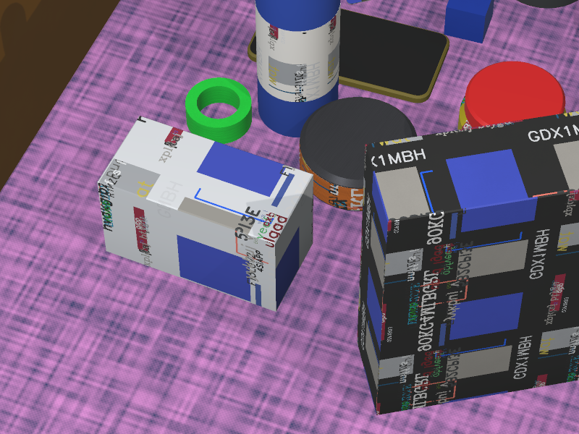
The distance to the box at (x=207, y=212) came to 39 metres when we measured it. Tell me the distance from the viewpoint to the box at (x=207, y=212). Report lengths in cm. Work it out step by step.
39 metres can't be right, so I'll go by the picture.
Real size ≈ 10.0 cm
Endpoints: (181, 277), (228, 146)
Size in pixels = √((228 - 181)² + (277 - 146)²) = 139 px
Focal length ≈ 1980 px
Distance = focal length · real size / size in pixels = 1980 · 10.0 / 139 = 142.4 cm
